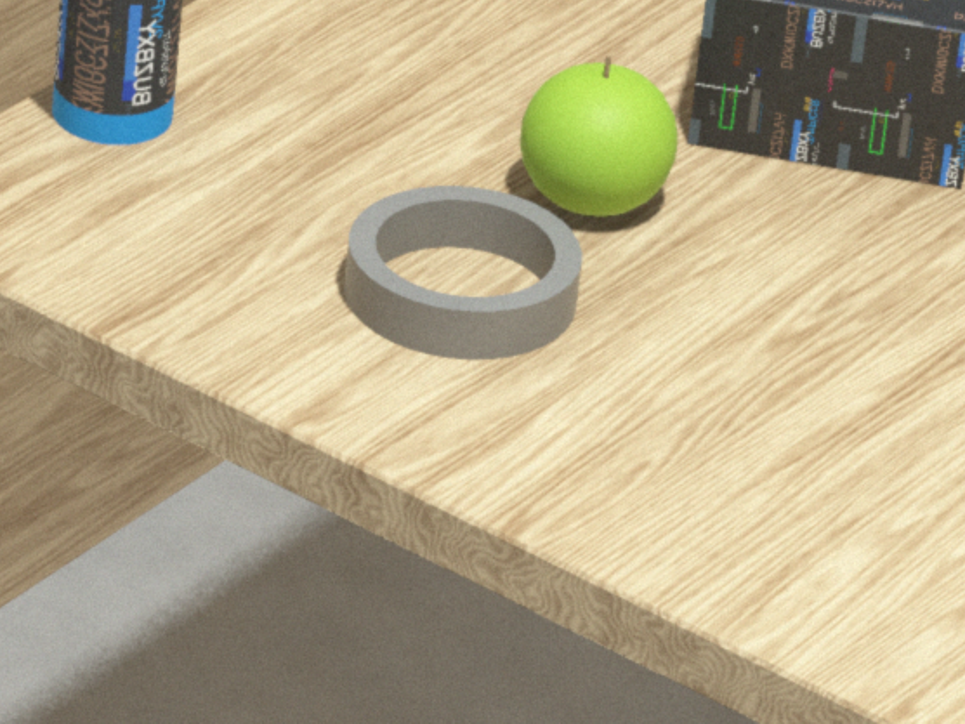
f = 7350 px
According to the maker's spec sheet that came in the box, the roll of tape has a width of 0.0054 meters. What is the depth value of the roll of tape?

3.05 meters

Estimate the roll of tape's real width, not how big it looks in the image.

About 0.1 meters, going by the photo. Is 0.0054 meters a typo?

